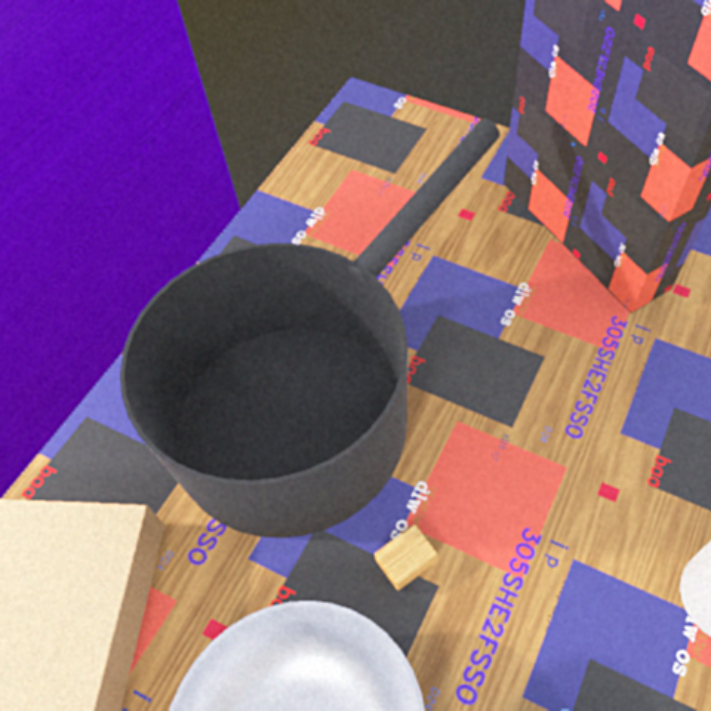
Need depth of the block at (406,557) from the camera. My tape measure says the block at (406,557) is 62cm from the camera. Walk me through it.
Distance from the camera = 62.0 cm (as stated)
No estimate is needed, so the answer is 62.0 cm.
